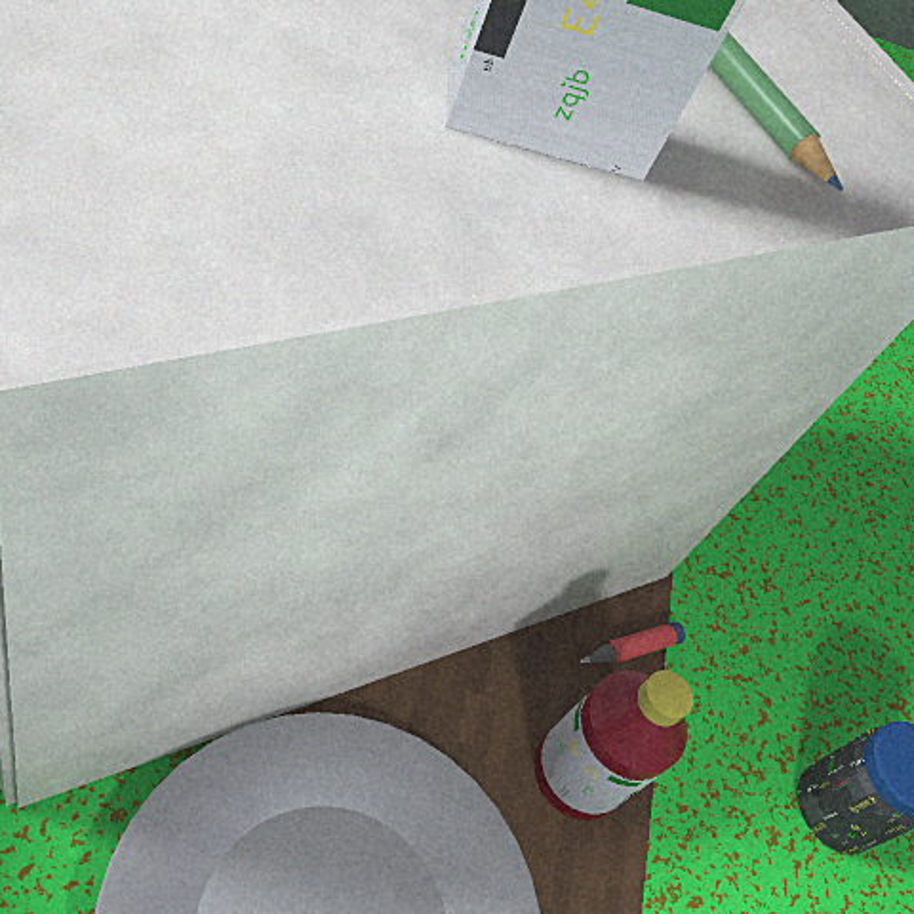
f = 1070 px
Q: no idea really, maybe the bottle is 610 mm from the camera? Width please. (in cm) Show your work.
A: Distance ≈ 66.2 cm
Edges: (581, 703), (652, 779)
Size in the image = √((652 − 581)² + (779 − 703)²) = 104 px
Actual size = distance × size in the image / focal length = 66.2 × 104 / 1070 = 6.4 cm
